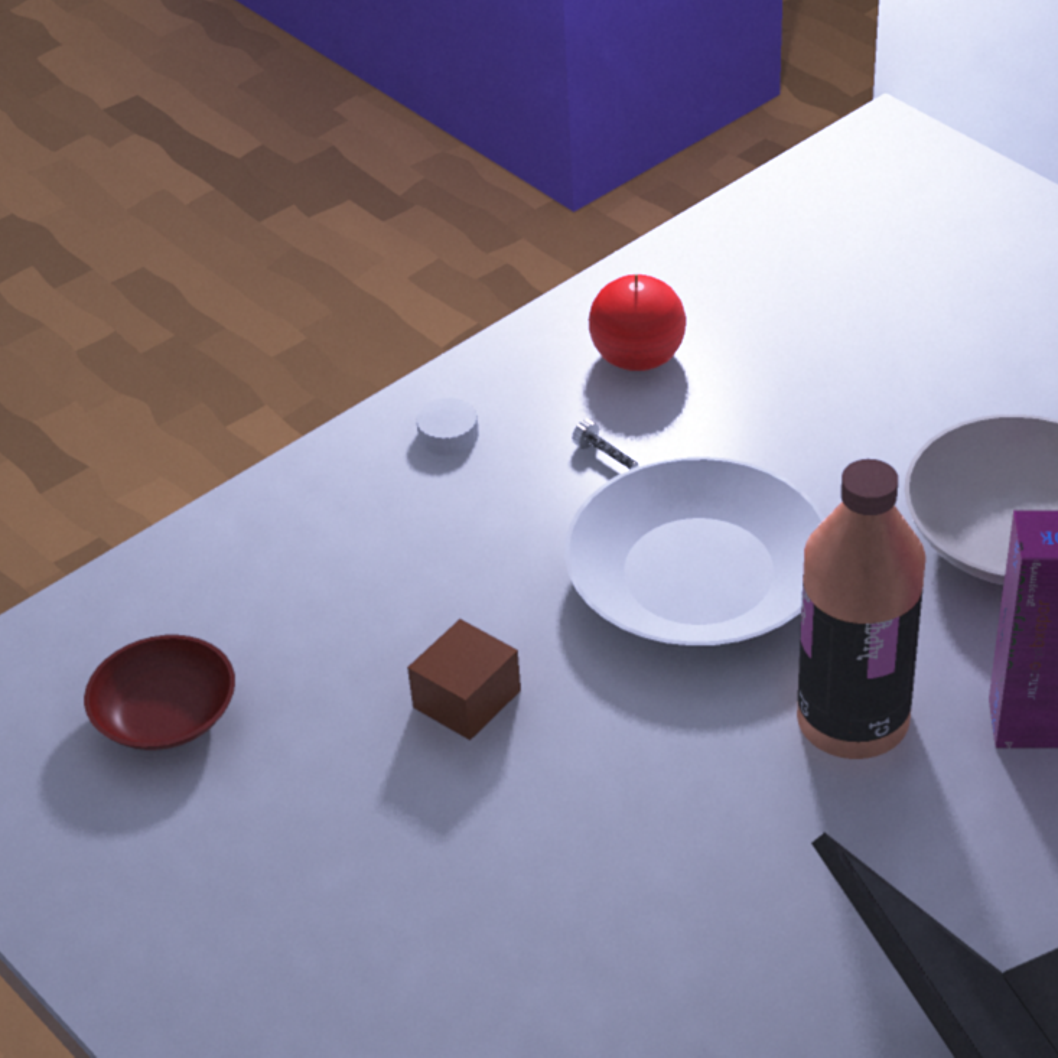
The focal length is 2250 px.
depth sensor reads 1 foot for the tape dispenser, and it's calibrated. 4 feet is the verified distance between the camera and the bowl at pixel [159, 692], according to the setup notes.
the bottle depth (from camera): 4 feet.
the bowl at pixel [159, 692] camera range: 4 feet.
